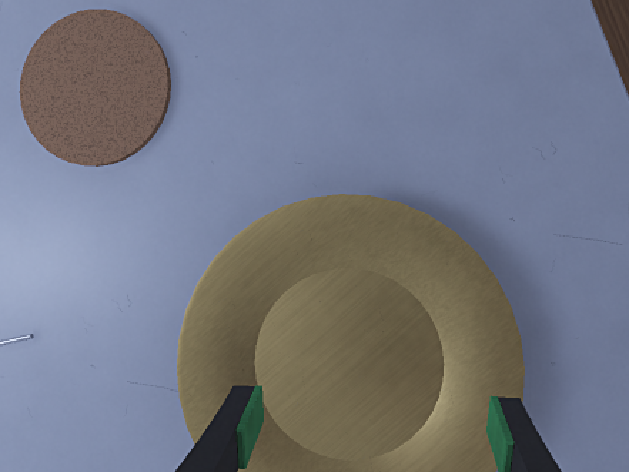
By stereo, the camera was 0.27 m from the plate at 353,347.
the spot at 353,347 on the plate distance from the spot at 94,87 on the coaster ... 0.222 m
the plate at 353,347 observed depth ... 0.27 m
